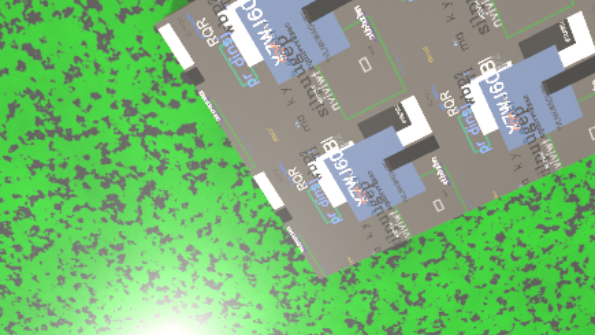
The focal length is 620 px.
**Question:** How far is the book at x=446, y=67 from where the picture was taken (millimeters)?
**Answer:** 302 mm

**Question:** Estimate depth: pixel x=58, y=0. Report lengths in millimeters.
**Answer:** 316 mm

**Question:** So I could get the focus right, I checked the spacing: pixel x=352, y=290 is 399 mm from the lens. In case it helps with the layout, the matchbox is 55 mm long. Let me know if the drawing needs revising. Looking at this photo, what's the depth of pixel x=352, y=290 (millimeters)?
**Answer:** 399 mm

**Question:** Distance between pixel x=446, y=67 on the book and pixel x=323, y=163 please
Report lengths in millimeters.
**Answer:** 84 mm

